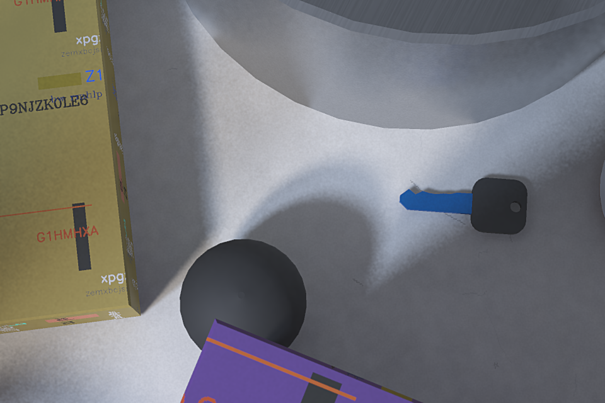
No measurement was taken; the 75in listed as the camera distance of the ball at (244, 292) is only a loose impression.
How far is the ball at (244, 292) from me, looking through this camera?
approximately 17.4in
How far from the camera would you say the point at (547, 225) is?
approximately 19.3in
